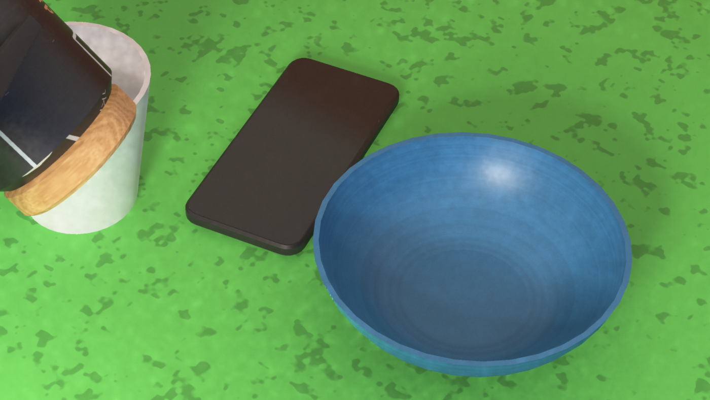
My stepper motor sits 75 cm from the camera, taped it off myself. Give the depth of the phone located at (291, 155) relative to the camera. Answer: ~89.4 cm.
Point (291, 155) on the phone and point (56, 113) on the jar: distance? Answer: ~27.9 cm.
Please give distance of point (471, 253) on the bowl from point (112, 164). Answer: ~19.8 cm.
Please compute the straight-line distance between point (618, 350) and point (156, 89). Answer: ~32.3 cm.
